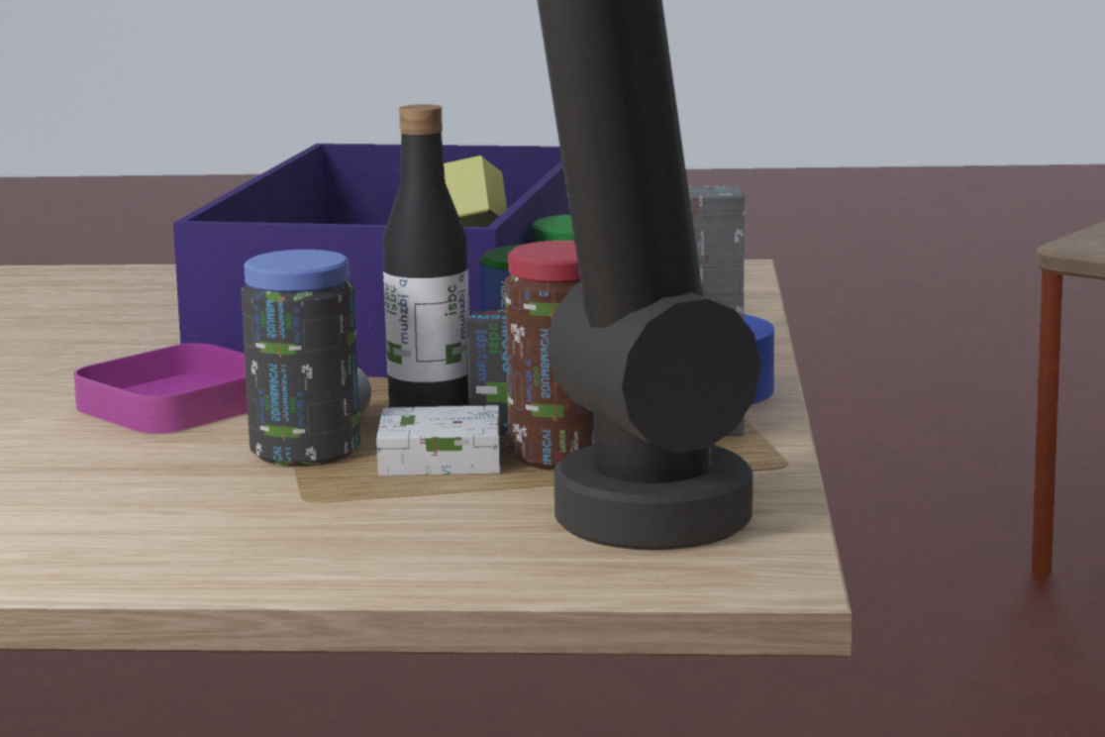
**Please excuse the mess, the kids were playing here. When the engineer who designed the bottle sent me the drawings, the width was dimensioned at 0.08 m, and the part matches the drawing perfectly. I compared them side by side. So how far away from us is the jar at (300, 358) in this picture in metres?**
About 2.02 metres.

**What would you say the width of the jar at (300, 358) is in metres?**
About 0.1 metres.

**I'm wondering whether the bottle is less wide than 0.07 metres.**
No.

